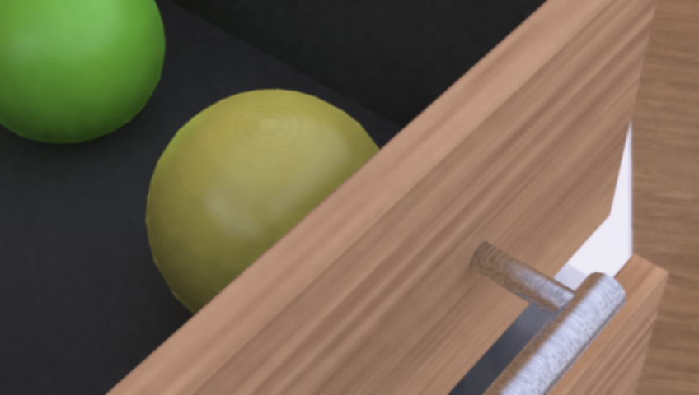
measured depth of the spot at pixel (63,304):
38.1 cm
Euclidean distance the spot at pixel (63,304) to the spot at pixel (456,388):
14.3 cm
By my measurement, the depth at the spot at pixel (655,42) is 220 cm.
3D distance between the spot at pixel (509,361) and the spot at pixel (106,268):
15 cm
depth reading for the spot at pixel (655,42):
220 cm
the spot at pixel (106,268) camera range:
38.2 cm
